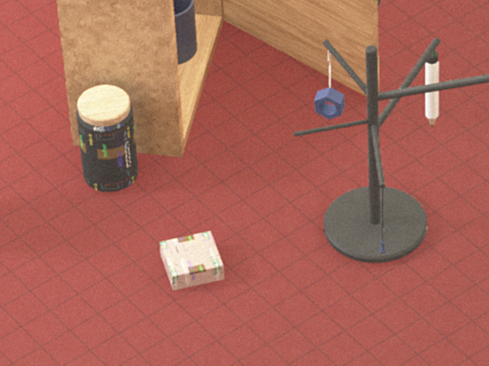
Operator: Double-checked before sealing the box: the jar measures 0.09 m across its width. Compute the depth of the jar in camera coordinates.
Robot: Depth: 5 m.
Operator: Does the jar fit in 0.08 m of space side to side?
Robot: No
